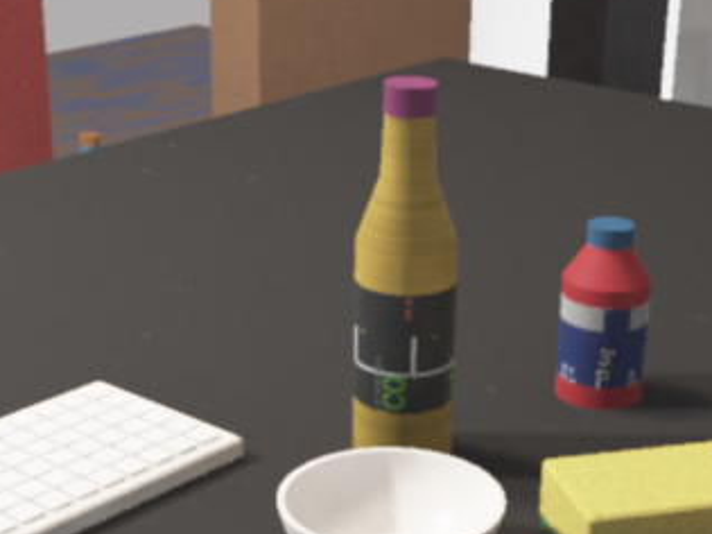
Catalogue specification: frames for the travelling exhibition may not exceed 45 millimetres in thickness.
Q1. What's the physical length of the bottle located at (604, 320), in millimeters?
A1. 125

